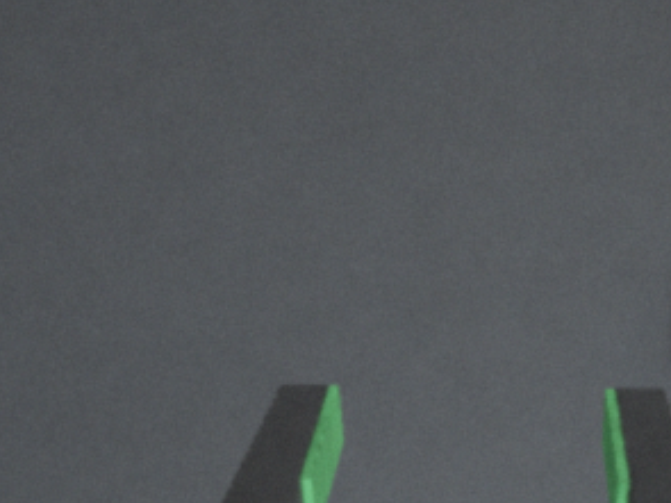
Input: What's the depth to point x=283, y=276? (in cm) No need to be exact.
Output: 25
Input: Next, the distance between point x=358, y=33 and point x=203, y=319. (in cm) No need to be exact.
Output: 8
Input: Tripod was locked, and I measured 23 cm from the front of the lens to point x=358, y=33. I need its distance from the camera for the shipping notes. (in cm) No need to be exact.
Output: 23
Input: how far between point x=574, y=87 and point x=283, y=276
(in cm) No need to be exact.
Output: 8
